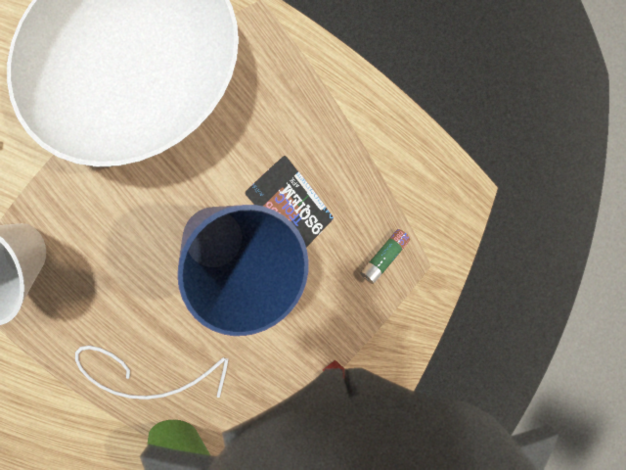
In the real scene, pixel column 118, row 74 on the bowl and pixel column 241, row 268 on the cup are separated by 199 millimeters, point to point.
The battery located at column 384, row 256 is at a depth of 355 millimeters.
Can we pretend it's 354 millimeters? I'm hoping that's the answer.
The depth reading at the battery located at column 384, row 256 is 355 millimeters.
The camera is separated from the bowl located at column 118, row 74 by 207 millimeters.
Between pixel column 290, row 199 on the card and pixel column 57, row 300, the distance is 244 millimeters.
